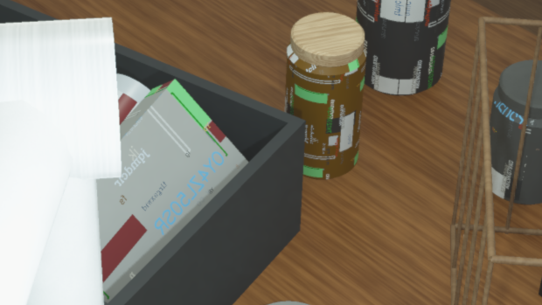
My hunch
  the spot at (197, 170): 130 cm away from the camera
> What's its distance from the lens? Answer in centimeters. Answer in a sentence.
The spot at (197, 170) sits about 117.7 cm away.
